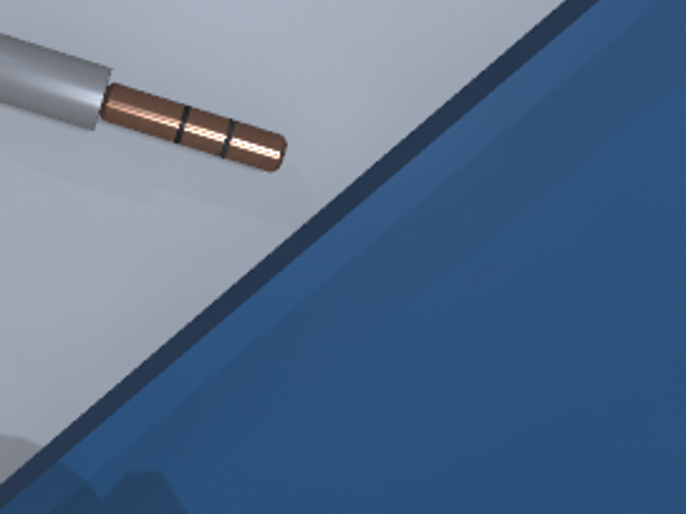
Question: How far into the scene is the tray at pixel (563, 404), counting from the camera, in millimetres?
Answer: Looks like 225 millimeters.

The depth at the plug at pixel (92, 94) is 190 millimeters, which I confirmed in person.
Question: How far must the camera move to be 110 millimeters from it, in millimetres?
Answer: It works out to 80 millimeters.

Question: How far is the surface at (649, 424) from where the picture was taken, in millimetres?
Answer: The camera is 227 millimeters from the surface at (649, 424).

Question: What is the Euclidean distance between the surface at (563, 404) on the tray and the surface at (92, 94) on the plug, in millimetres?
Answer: 99 millimeters

